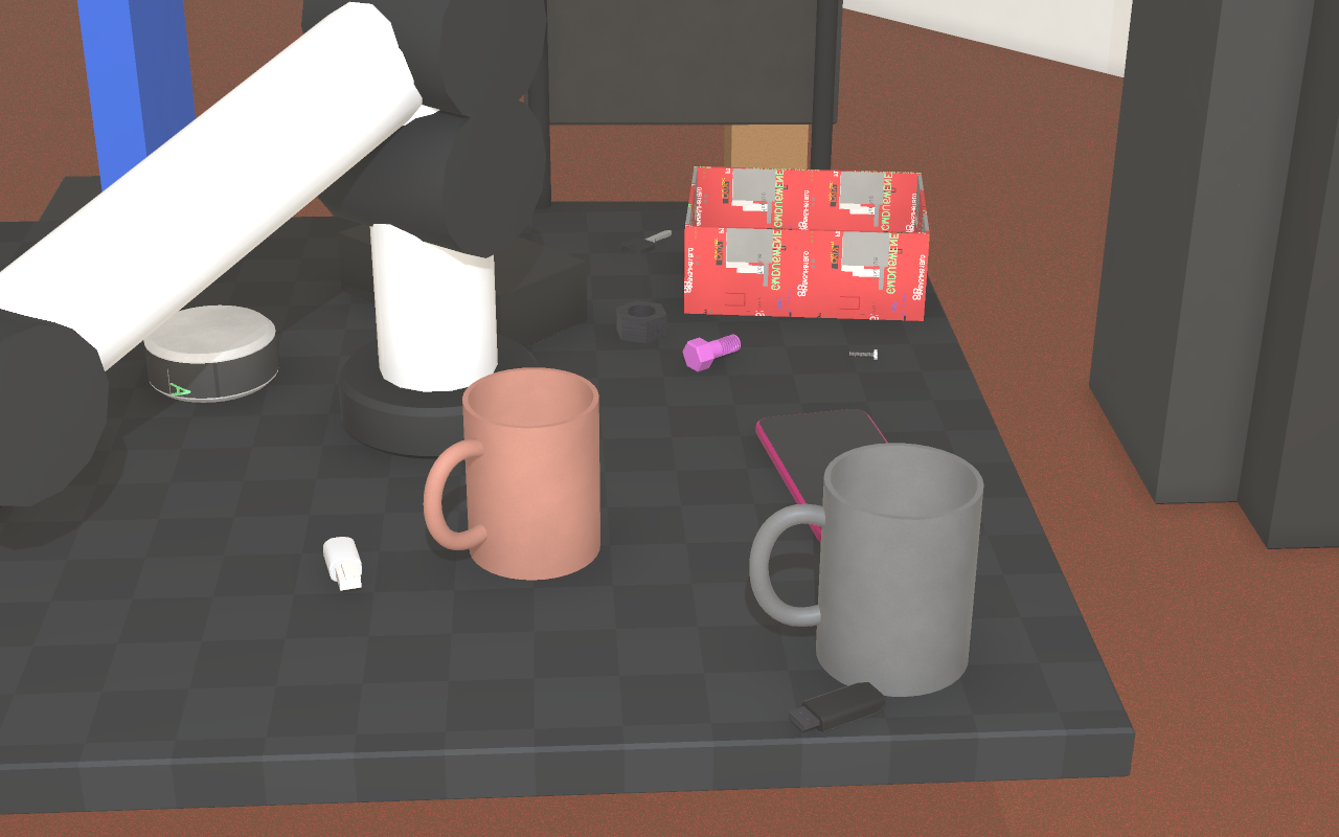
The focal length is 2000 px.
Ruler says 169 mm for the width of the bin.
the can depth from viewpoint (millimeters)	1282
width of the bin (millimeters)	169
